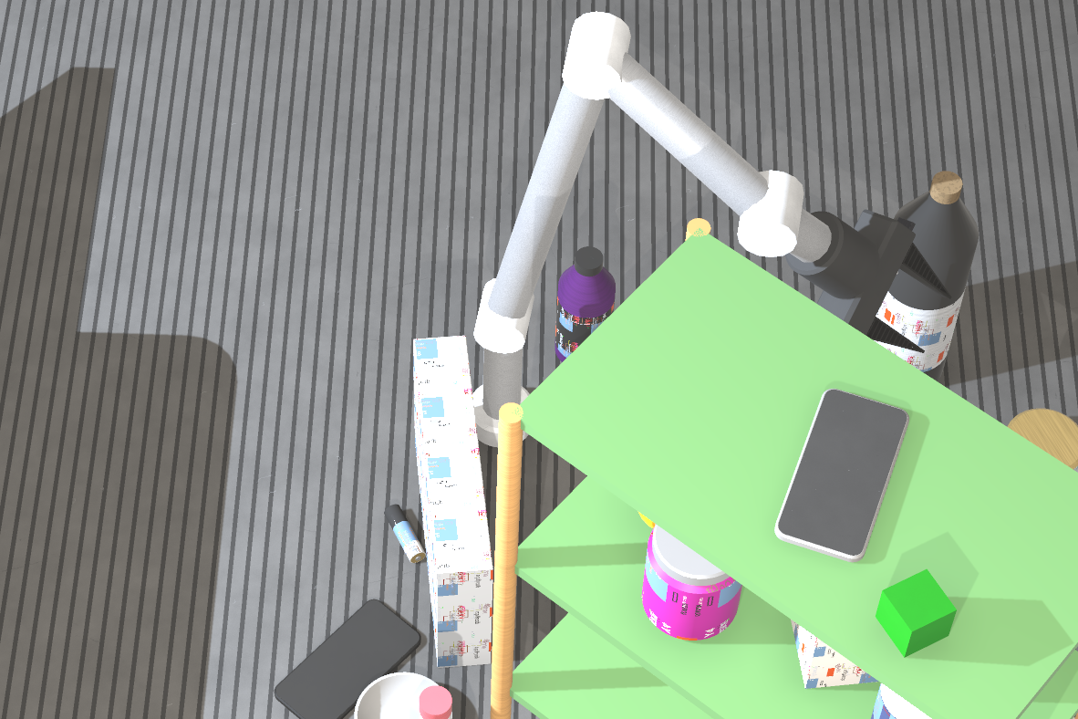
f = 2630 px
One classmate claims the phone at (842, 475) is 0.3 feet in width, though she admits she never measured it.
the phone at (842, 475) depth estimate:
6.5 feet
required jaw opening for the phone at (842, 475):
0.2 feet
